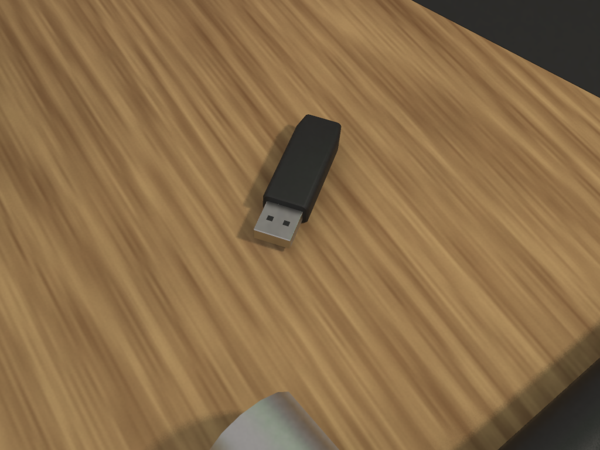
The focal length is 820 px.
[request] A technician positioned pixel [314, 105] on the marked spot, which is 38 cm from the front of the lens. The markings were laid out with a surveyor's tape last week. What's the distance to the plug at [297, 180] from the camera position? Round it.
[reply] 34 cm
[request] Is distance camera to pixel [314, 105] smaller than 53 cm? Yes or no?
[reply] yes
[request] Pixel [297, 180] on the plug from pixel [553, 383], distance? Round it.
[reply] 13 cm
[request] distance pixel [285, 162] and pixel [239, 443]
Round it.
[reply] 13 cm
